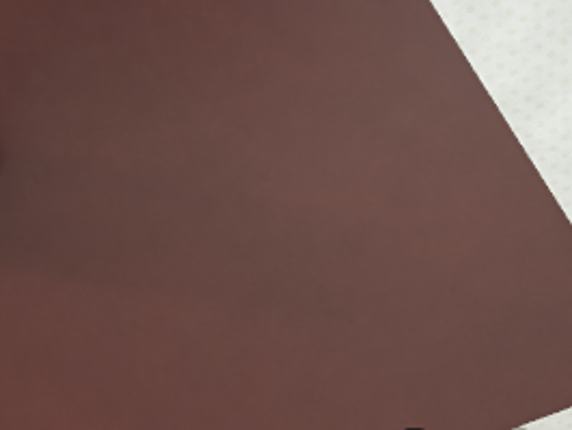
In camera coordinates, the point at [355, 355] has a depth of 7.6 inches.
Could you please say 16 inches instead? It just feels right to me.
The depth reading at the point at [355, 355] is 7.6 inches.
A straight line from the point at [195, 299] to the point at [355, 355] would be 1.3 inches long.
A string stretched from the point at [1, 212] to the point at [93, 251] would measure 0.7 inches.
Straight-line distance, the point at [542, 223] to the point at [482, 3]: 43.5 inches.
